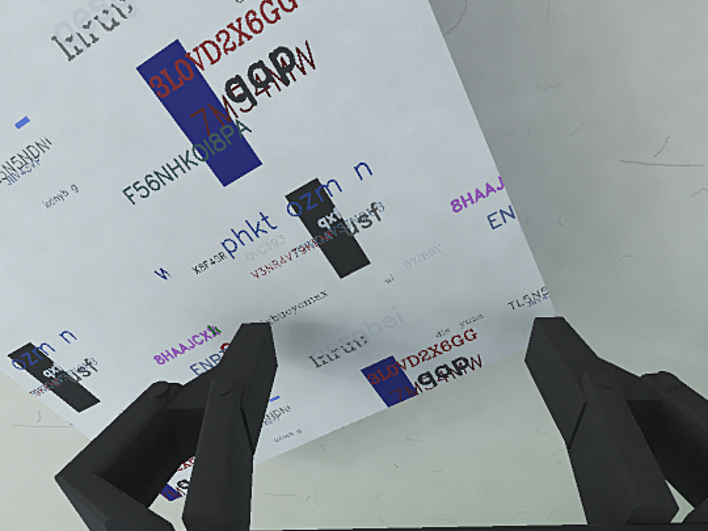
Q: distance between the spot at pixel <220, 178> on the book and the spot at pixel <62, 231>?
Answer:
Estimated: 48 millimeters.
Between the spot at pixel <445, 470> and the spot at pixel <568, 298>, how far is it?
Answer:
~113 millimeters
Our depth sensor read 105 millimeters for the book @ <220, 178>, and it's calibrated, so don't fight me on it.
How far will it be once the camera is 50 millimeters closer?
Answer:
It works out to 55 millimeters.
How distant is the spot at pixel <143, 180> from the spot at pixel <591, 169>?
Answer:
It comes to 143 millimeters.
